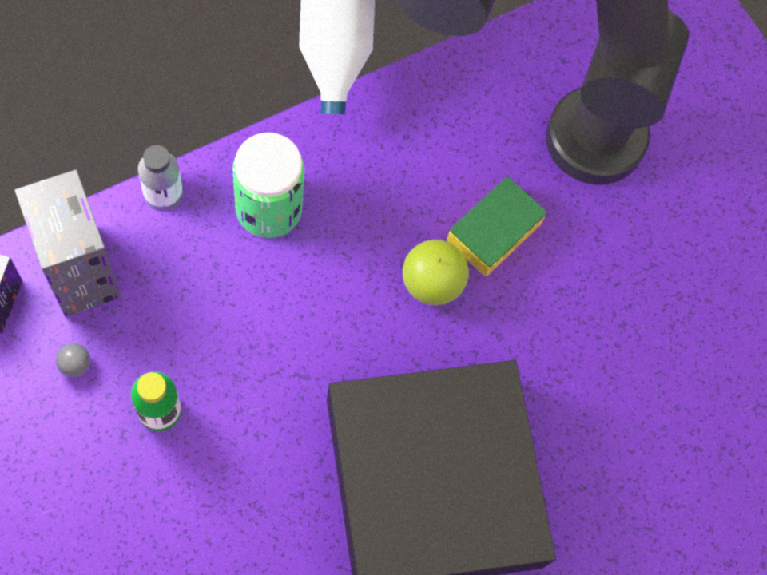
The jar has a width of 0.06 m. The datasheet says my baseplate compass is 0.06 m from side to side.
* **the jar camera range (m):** 1.08
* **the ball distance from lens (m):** 1.1
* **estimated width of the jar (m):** 0.06
